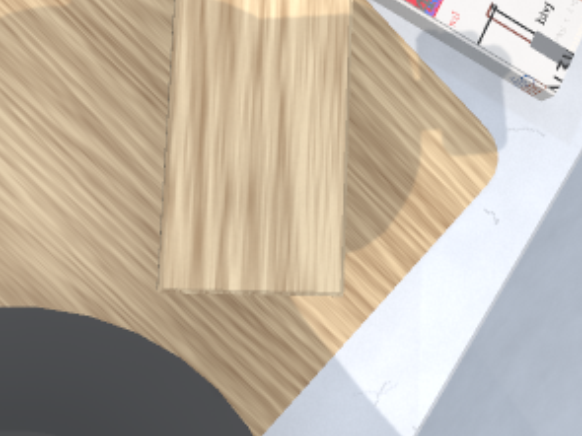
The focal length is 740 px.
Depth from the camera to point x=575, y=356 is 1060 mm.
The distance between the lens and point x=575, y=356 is 1060 mm.
